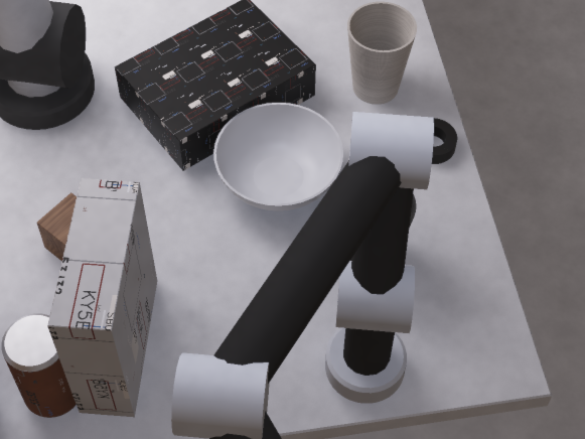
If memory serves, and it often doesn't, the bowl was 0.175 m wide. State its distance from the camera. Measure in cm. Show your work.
Real size ≈ 15.7 cm
Edge pixels: (214, 157), (342, 157)
Apparent size = 342 - 214 = 128 px
Focal length ≈ 1090 px
Depth = focal length × real size / apparent size = 1090 × 15.7 / 128 = 133.7 cm
